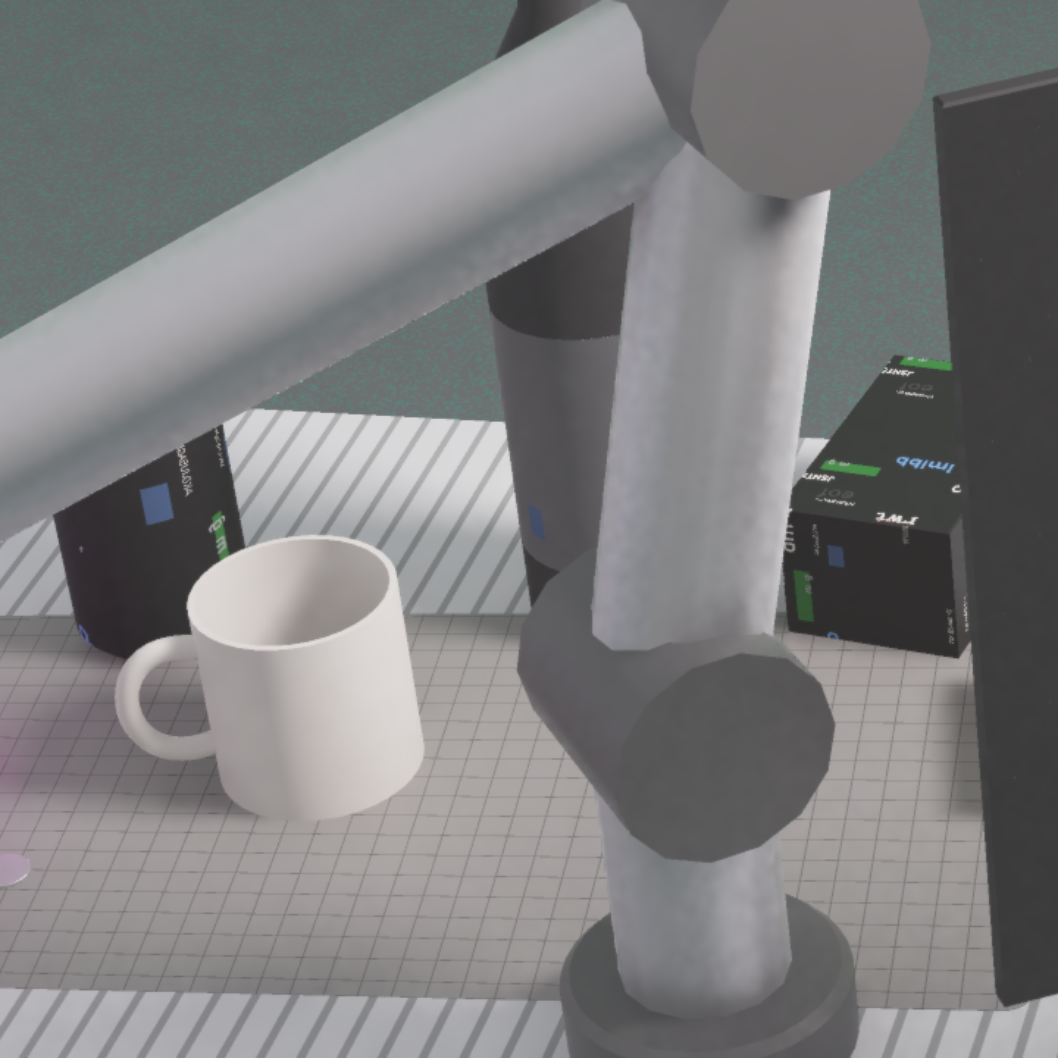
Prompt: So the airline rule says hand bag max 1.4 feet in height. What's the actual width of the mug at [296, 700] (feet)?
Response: 0.4 feet

